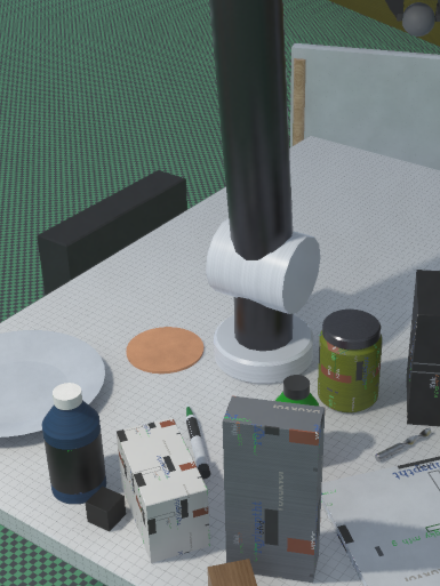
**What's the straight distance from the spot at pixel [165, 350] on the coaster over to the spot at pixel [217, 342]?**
About 83 mm

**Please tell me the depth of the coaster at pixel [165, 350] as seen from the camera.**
About 1345 mm

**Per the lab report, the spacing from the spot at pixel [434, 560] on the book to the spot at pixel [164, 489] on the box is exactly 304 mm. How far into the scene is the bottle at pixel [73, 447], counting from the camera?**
About 1124 mm

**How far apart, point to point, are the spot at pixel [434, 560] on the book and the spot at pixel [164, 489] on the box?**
304 mm

